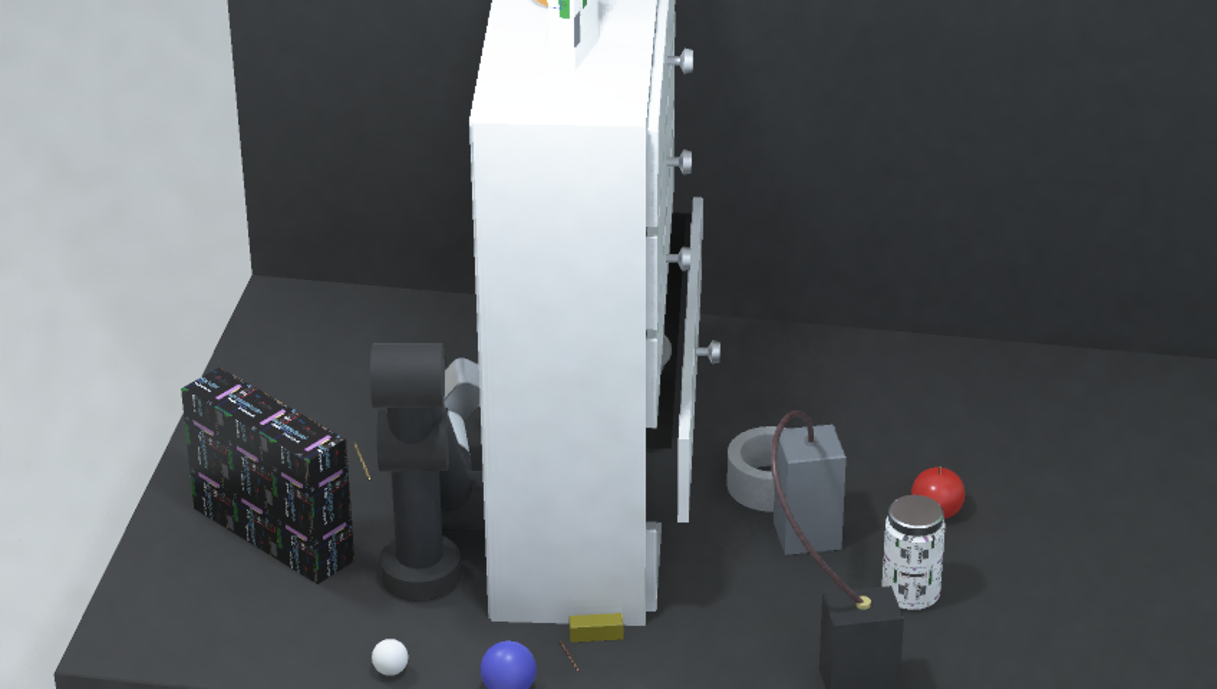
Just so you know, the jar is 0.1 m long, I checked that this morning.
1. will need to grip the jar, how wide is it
0.05 m
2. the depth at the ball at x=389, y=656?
2.43 m
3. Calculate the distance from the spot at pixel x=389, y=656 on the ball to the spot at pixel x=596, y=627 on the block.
0.18 m
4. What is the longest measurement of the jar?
0.1 m
